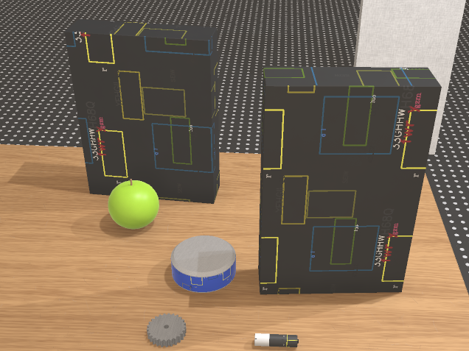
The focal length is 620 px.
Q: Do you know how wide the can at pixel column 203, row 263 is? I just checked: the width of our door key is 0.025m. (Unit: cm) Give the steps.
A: Distance ≈ 79.8 cm
Endpoints: (171, 264), (235, 264)
Size in pixels = 235 - 171 = 64 px
True size = distance × size in pixels / focal length = 79.8 × 64 / 620 = 8.2 cm
